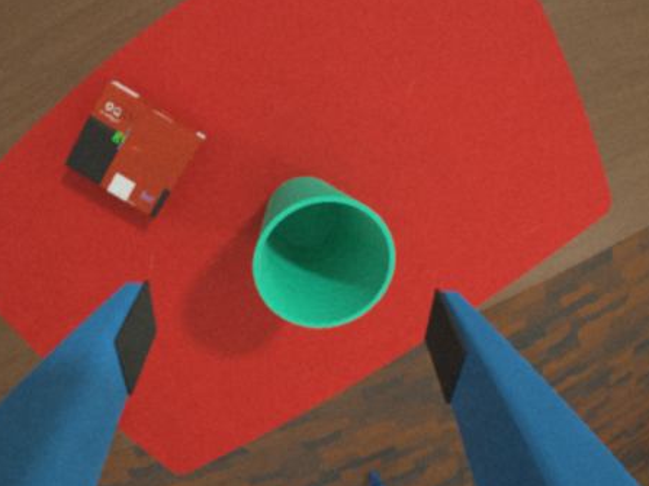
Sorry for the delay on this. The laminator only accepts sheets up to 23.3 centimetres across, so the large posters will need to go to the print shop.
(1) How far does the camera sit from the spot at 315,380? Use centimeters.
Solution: 39.9
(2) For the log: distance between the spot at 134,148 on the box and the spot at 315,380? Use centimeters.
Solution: 25
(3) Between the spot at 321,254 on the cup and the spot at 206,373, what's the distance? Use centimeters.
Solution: 15.2
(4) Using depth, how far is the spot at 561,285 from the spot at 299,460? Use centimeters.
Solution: 116.3
